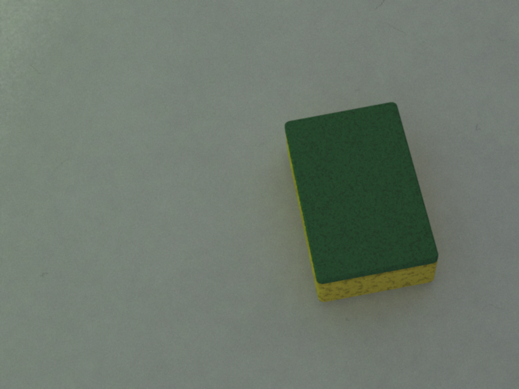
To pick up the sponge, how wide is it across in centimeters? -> ~6.6 cm
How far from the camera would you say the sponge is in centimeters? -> ~52.4 cm
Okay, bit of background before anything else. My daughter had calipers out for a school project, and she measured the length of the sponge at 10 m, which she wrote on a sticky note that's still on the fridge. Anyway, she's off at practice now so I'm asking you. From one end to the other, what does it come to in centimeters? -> 10 m can't be right. It looks like about 10.4 cm.
